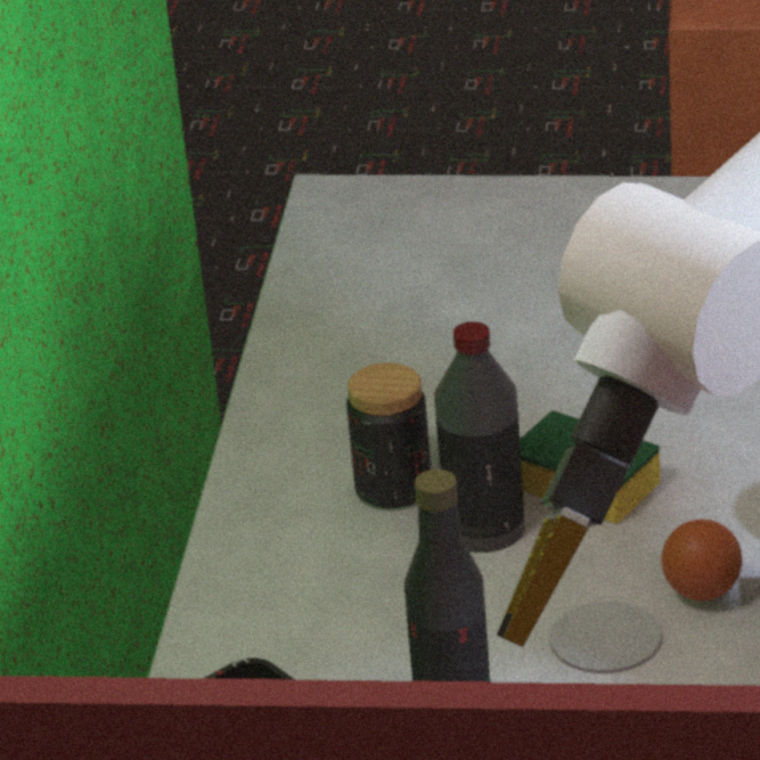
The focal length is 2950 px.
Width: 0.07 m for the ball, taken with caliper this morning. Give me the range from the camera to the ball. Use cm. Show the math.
Actual span: about 7.0 cm (given)
Opposite edges: (662, 560), (742, 560)
Span in pixels = 742 - 662 = 80 px
Depth = focal length * actual span / span in pixels = 2950 * 7.0 / 80 = 258.1 cm
